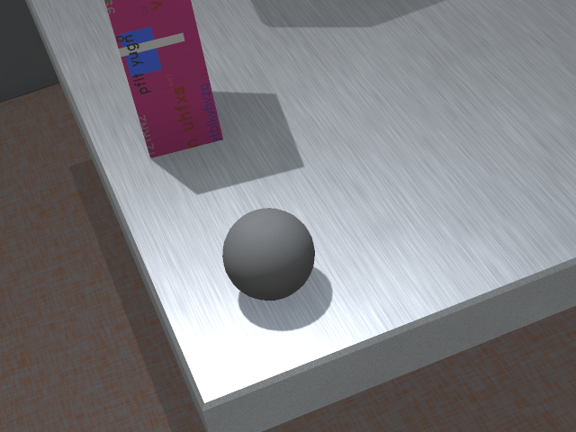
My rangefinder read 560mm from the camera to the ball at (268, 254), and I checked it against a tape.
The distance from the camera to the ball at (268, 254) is 560mm.
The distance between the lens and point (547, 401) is 1737mm.
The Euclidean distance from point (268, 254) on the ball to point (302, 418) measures 1257mm.
